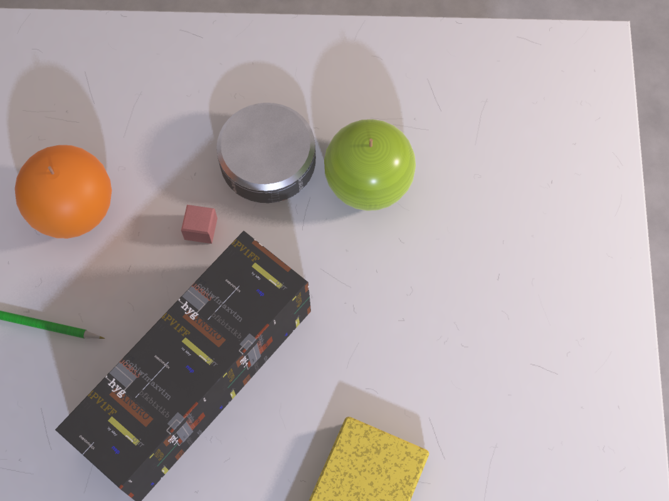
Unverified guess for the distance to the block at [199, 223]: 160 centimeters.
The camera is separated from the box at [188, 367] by 80.1 centimeters.
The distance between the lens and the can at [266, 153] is 91.1 centimeters.
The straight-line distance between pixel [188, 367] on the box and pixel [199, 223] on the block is 14.8 centimeters.
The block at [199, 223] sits 89.9 centimeters from the camera.
